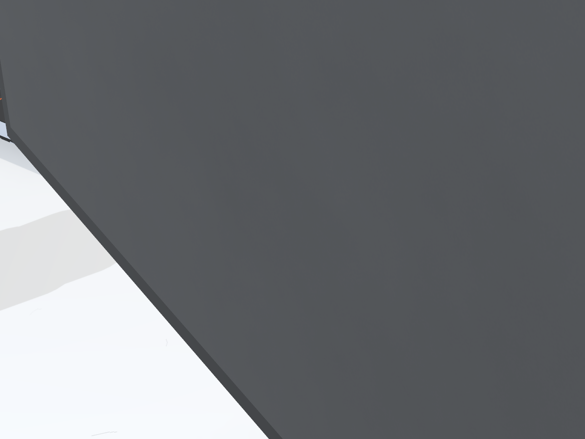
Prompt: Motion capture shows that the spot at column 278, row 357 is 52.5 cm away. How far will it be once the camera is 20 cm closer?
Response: 32.5 cm

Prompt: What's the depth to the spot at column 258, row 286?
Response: approximately 51.8 cm

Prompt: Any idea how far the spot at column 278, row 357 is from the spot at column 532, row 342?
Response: approximately 17.2 cm

